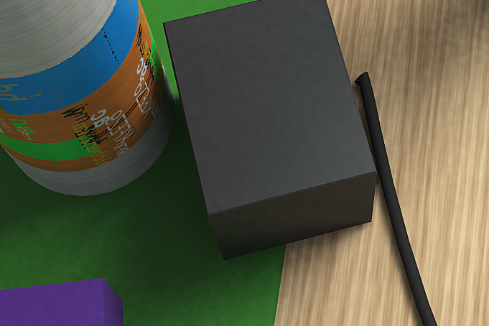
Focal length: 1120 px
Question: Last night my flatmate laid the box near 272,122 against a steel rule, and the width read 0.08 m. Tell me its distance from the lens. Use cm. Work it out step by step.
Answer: Actual span = 8.0 cm, as given
Edge pixels: (190, 142), (356, 102)
Apparent span = √((356 − 190)² + (142 − 102)²) = 171 px
Depth = focal length × actual span / apparent span = 1120 × 8.0 / 171 = 52.4 cm
